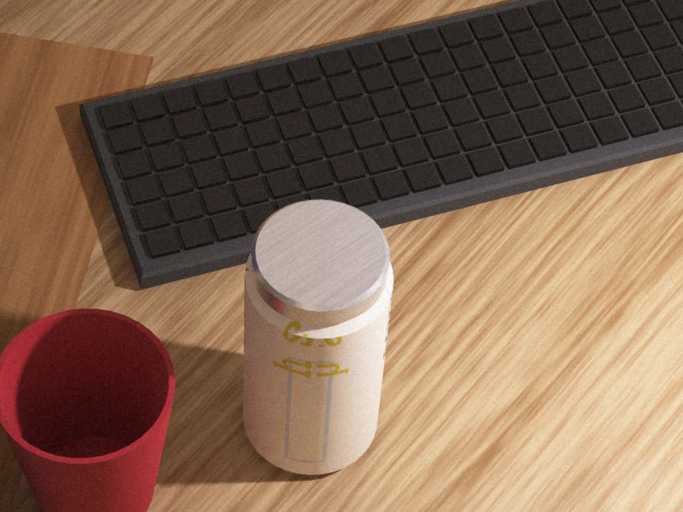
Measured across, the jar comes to 7 centimetres.
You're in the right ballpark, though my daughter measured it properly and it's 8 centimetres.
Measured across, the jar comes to 8 centimetres.
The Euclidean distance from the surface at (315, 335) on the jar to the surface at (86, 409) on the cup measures 18 centimetres.
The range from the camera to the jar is 107 centimetres.
